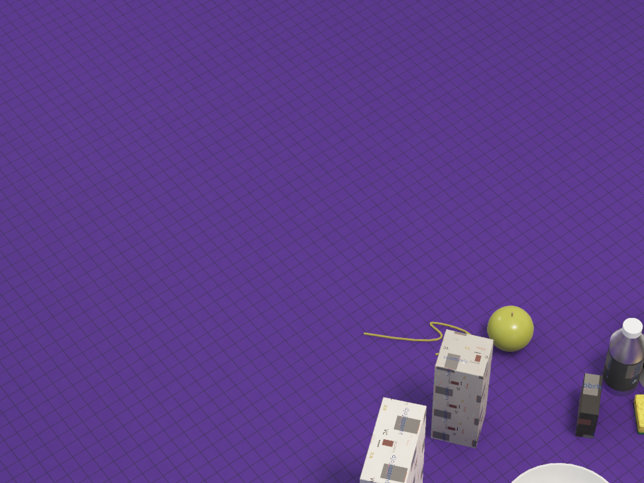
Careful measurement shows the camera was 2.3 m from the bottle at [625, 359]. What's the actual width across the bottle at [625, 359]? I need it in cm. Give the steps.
Depth = 230.0 cm, as given
Opposite edges: (607, 352), (643, 361)
Size in pixels = √((643 − 607)² + (361 − 352)²) = 37 px
Focal length ≈ 1500 px
Real size = depth × size in pixels / focal length = 230.0 × 37 / 1500 = 5.7 cm
